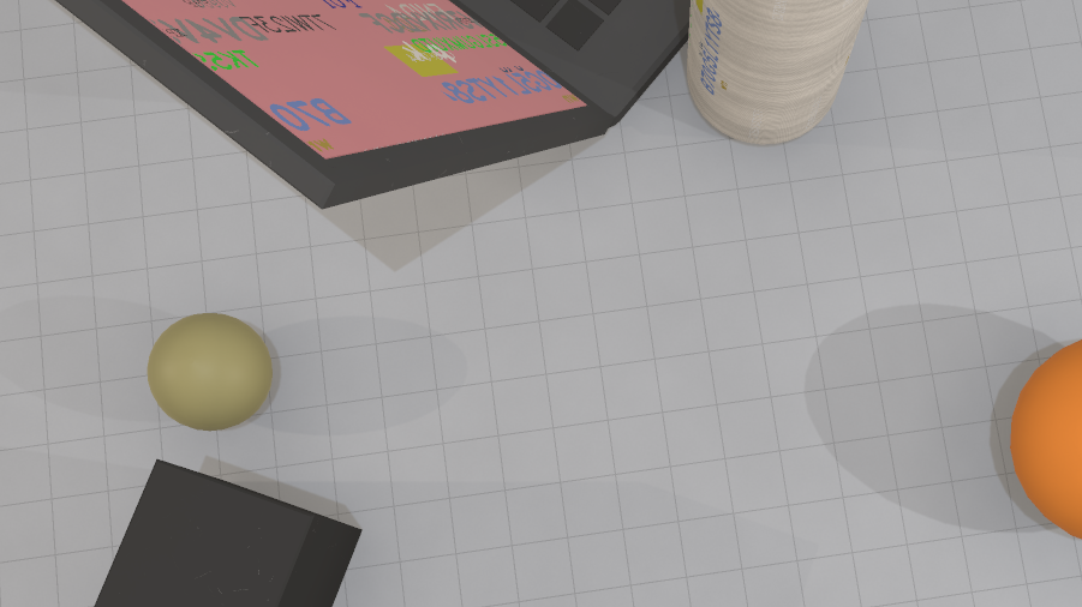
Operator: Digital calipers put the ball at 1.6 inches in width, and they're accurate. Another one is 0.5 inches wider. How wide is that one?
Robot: 2.1 inches
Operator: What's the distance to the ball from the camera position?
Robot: Roughly 17.9 inches
